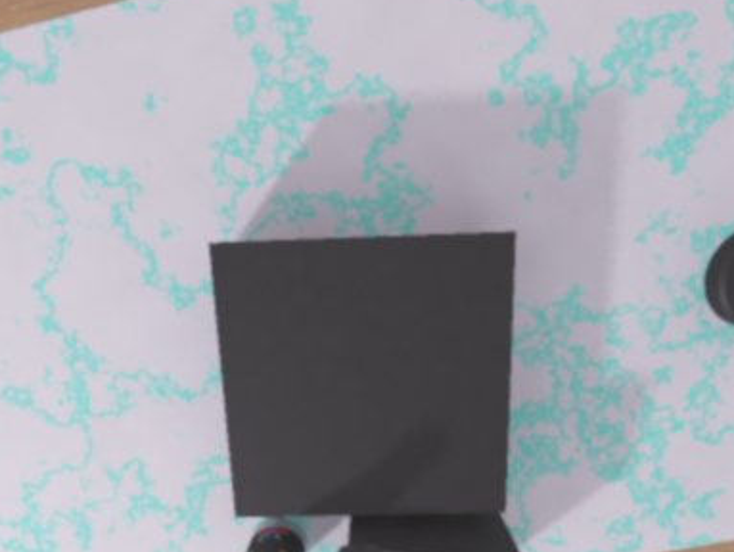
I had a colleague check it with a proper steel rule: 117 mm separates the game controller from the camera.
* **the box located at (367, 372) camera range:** 344 mm
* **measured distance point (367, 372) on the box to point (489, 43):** 279 mm
